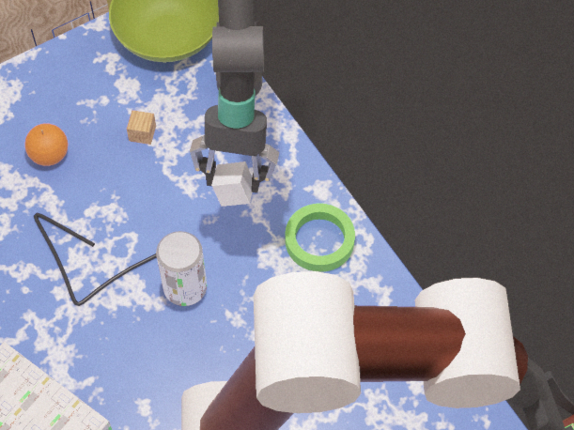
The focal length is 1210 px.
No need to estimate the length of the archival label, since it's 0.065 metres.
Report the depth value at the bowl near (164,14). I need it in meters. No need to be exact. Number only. 2.1
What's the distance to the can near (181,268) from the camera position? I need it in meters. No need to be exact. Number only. 1.7
